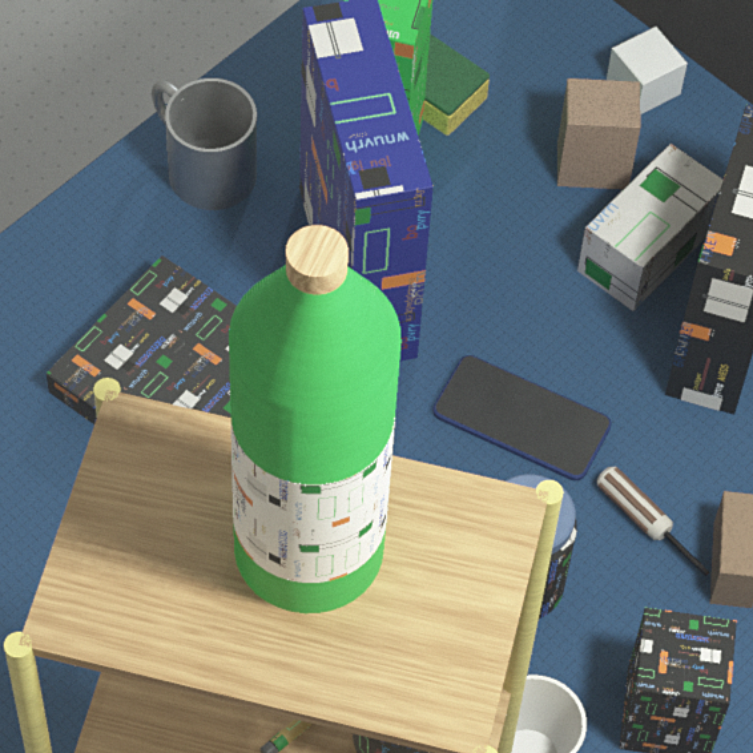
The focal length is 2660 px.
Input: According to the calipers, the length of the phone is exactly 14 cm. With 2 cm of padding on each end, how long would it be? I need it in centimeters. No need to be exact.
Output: 18 cm
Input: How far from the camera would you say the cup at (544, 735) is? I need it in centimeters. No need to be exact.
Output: 208 cm
